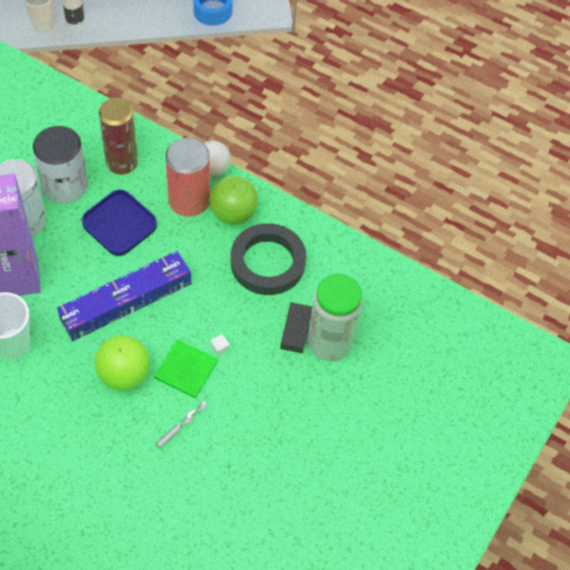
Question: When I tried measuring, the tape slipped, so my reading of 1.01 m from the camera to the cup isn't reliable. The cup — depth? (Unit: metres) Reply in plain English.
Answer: Maybe 1.61 m.

